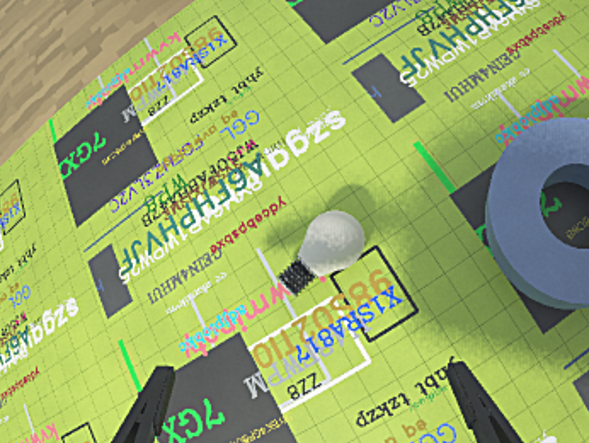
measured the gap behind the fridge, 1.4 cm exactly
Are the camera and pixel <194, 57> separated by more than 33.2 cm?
no
